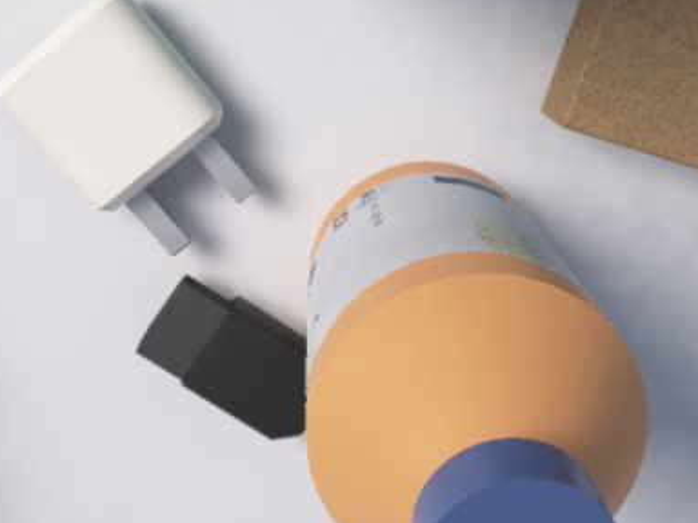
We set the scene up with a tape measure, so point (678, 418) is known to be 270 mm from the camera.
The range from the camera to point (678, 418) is 270 mm.
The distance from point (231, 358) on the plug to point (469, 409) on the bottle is 108 mm.
